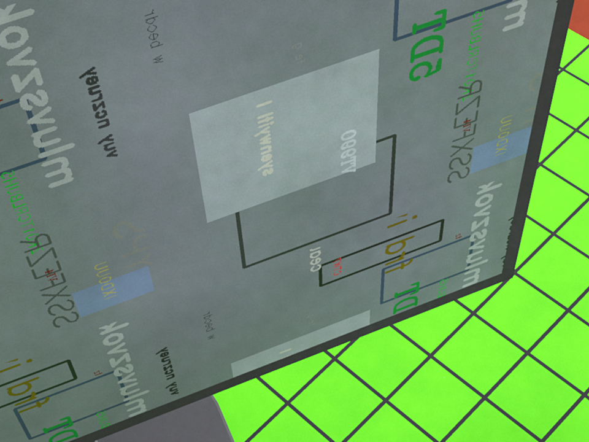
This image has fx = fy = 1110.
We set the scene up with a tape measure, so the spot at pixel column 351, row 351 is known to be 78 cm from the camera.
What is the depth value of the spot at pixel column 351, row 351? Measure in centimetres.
78 cm
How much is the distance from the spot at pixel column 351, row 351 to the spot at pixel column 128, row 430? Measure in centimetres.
16.4 cm
